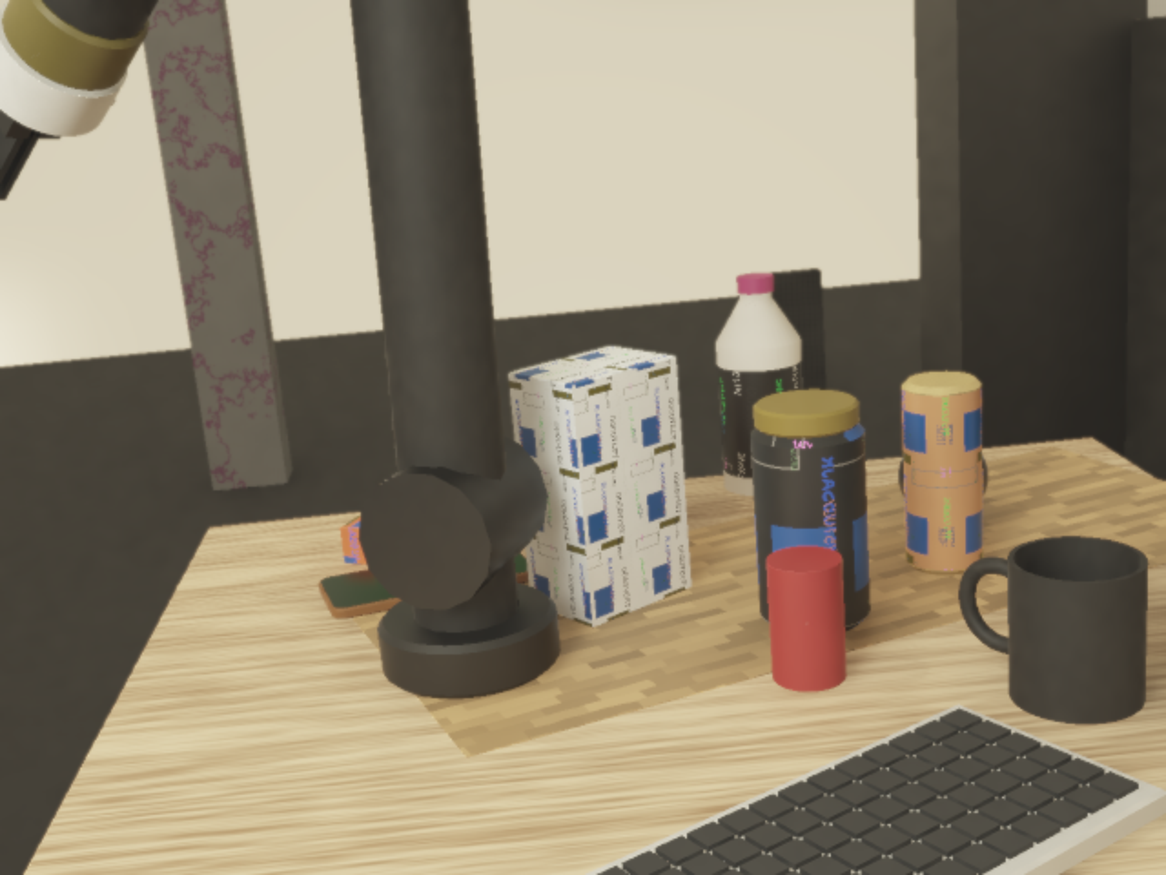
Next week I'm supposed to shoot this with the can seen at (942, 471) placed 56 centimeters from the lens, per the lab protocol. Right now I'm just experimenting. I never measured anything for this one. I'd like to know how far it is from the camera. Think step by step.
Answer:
True span ≈ 13.9 cm
Edges: (941, 372), (944, 574)
Span in pixels = √((944 - 941)² + (574 - 372)²) = 202 px
Focal length ≈ 1470 px
Distance from the camera = focal length · true span / span in pixels = 1470 · 13.9 / 202 = 101.2 cm
